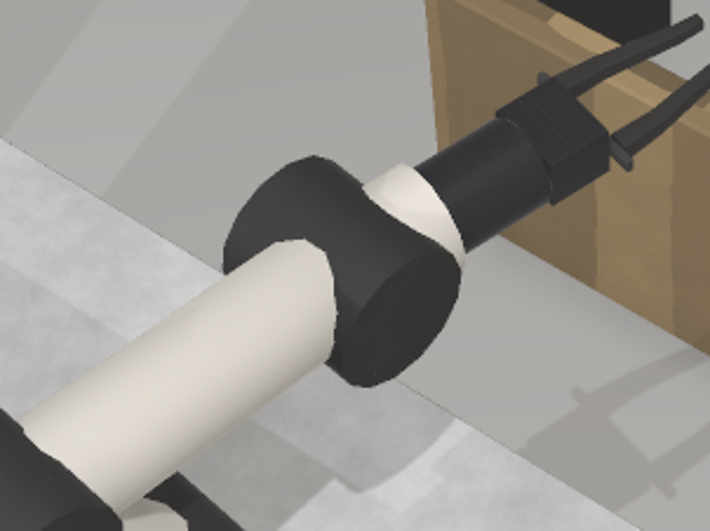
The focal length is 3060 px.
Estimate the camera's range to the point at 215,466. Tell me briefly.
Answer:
The point at 215,466 sits 2.2 m from the camera.
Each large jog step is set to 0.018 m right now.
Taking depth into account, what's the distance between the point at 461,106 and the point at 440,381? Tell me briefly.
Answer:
Straight-line distance, the point at 461,106 to the point at 440,381: 0.3 m.
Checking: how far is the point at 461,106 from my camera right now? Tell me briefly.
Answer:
In camera coordinates, the point at 461,106 has a depth of 3.3 m.
